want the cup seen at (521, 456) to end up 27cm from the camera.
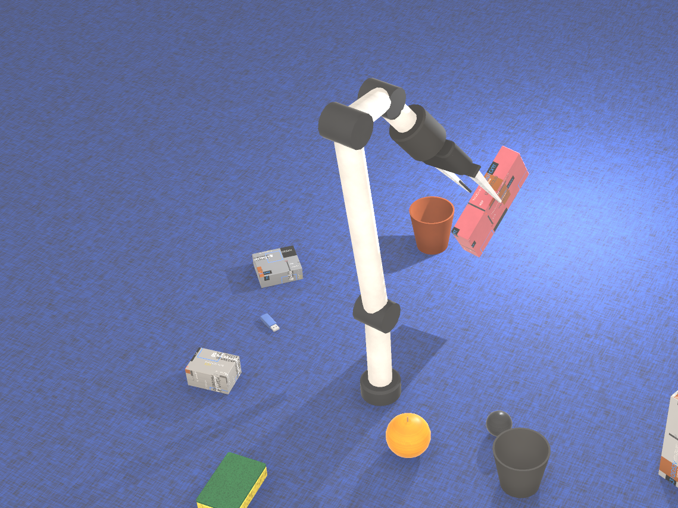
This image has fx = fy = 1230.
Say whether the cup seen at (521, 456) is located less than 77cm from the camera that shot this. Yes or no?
No
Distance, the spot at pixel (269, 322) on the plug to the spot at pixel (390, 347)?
approx 31cm
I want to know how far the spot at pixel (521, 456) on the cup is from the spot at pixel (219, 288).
Looks like 70cm.
